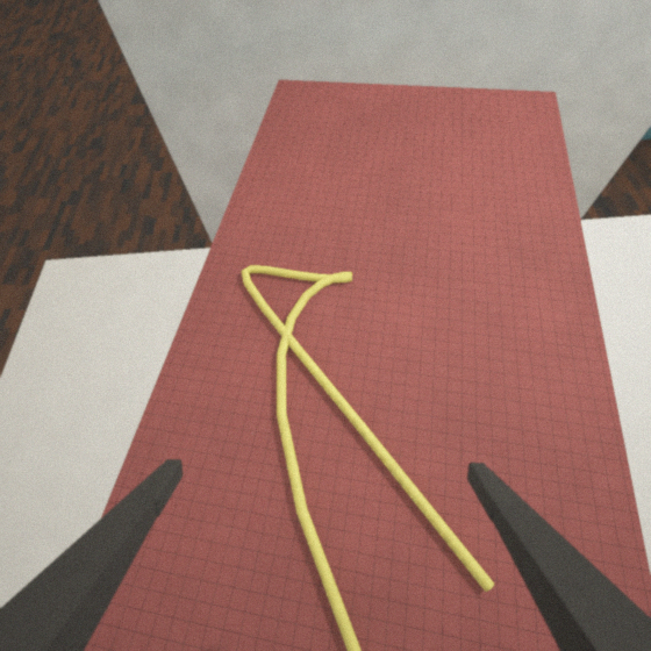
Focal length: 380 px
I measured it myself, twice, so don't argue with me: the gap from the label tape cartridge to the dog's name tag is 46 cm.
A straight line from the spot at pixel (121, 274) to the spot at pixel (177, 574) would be 22.8 cm long.
